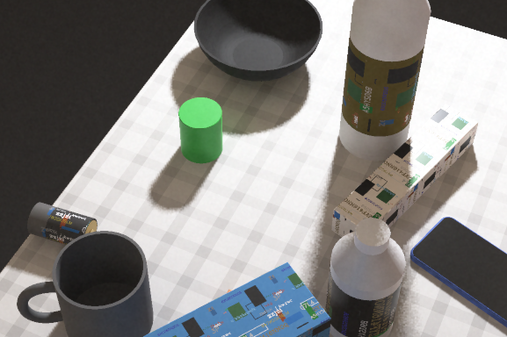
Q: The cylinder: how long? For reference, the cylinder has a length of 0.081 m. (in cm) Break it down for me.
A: Actual size = 8.1 cm, as given
No estimate is needed, so the answer is 8.1 cm.
